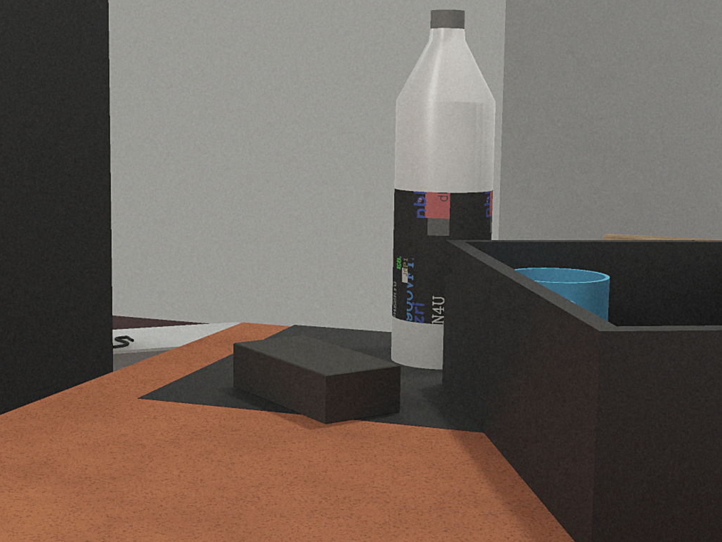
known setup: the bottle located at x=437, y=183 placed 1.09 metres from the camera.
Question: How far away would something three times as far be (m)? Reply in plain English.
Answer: That would be 3.27 metres.

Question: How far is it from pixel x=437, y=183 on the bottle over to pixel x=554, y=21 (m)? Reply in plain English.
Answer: I get 4.88 metres.

